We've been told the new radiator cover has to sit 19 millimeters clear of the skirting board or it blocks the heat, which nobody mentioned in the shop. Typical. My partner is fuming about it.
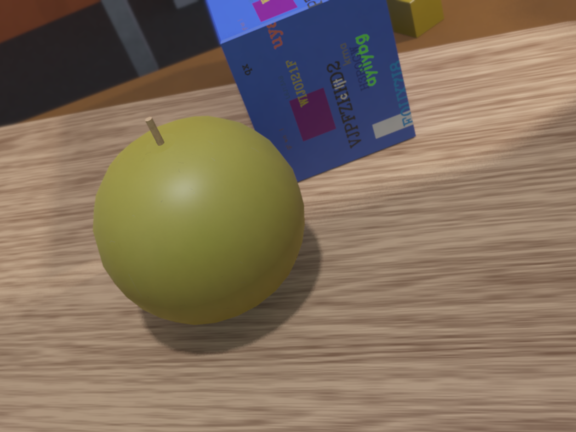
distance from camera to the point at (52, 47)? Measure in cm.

248.7 cm.

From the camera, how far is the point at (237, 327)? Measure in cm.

25.2 cm.

